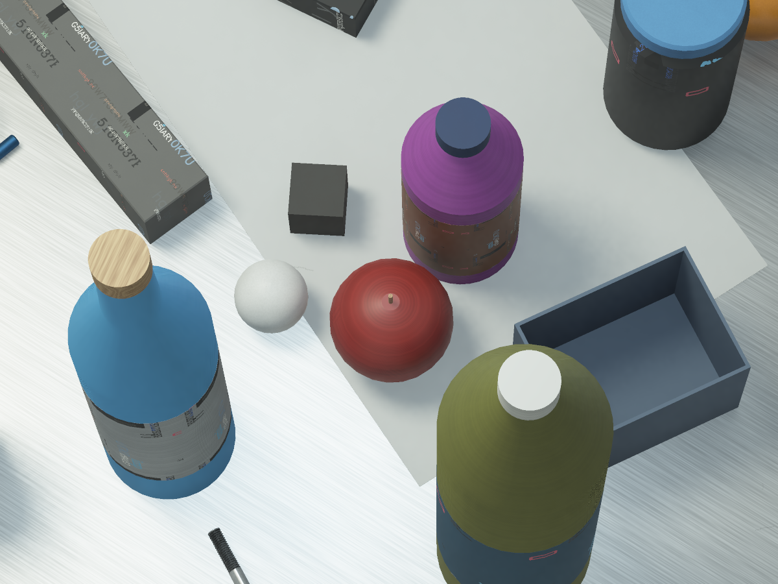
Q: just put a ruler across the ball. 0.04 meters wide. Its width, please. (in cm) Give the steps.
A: Real size = 4.0 cm (given)
No estimate is needed, so the answer is 4.0 cm.
